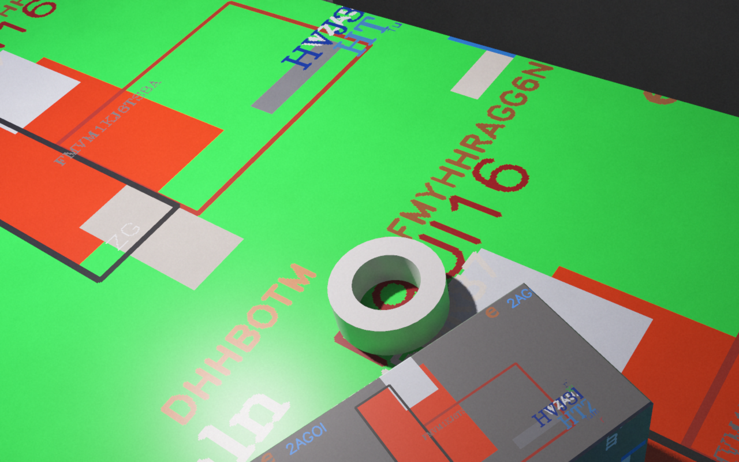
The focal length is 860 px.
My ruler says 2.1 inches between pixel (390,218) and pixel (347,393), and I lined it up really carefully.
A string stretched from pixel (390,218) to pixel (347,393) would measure 2.1 inches.
